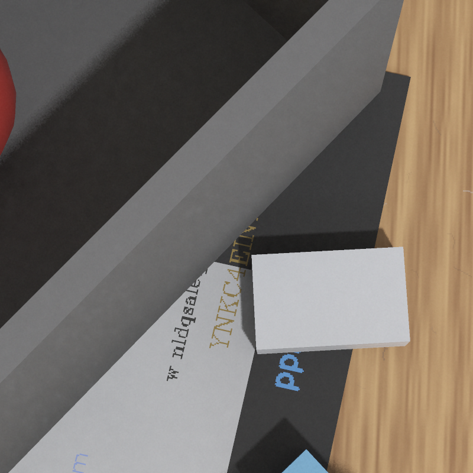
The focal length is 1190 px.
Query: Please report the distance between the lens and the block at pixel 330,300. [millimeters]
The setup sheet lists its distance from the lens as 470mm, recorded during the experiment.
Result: 470mm
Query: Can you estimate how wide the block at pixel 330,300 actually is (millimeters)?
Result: roughly 40mm
